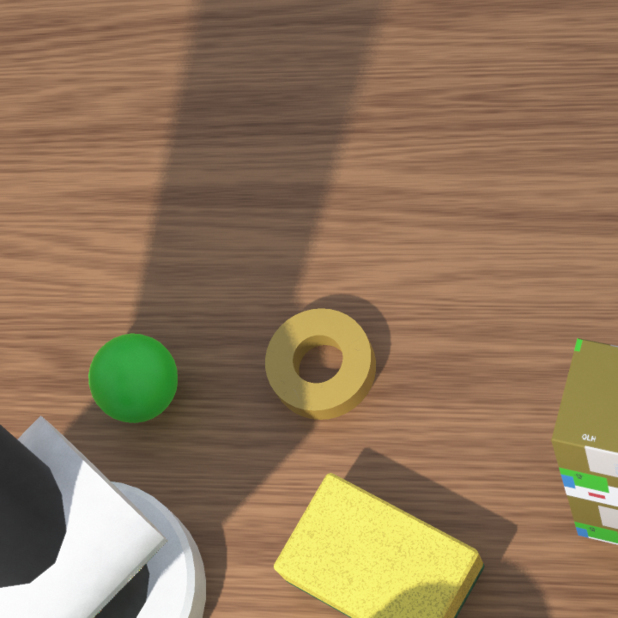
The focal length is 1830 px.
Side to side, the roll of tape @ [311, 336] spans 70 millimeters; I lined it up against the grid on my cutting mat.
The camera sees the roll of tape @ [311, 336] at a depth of 1214 millimeters.
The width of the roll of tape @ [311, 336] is 70 millimeters.
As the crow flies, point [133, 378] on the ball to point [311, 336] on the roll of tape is 122 millimeters.
